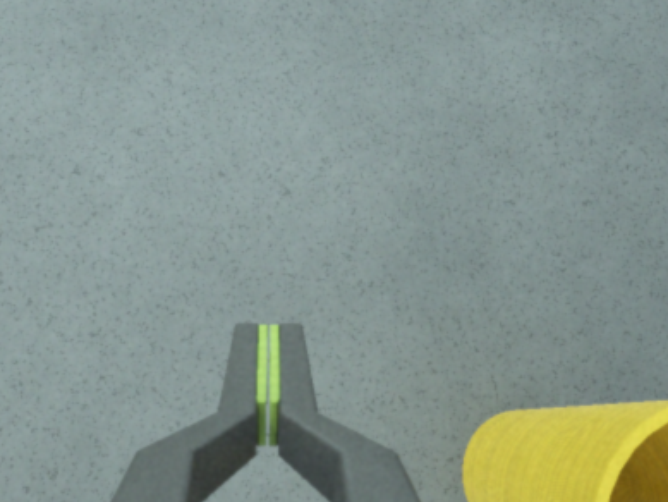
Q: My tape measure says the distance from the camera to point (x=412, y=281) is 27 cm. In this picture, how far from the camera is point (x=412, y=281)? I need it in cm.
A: 27 cm
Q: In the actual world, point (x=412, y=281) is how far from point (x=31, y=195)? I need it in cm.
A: 18.2 cm
